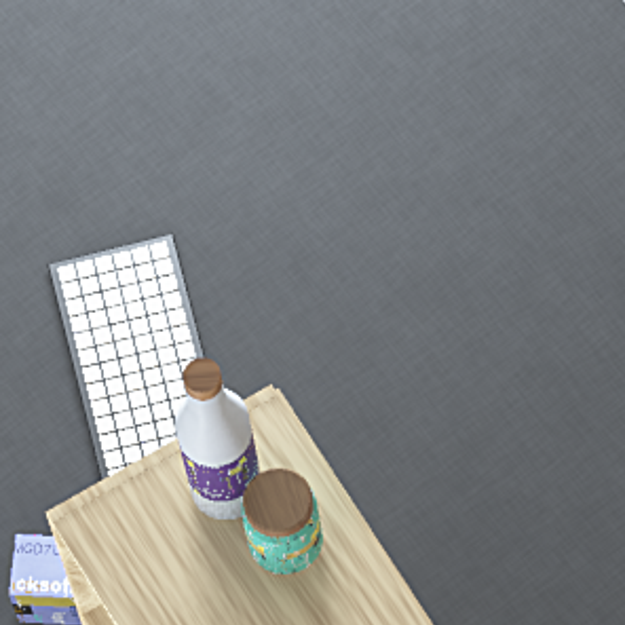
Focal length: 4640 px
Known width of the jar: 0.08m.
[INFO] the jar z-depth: 4.99m.
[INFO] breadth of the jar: 0.08m.
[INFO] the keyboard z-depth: 6.13m.
